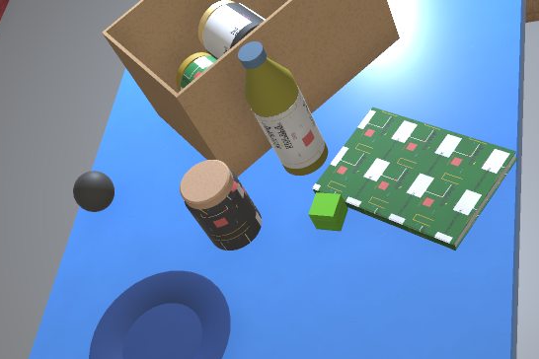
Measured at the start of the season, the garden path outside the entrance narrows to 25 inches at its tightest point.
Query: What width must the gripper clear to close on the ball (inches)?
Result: 2.1 inches
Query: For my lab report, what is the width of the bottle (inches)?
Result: 2.4 inches
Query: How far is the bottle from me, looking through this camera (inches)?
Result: 40.6 inches
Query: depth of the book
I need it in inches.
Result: 40.7 inches
